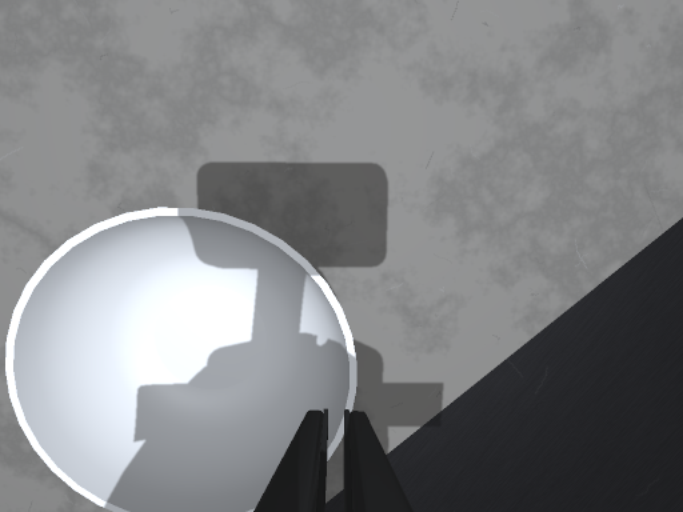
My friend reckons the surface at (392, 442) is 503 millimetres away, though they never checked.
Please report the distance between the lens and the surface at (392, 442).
About 239 millimetres.
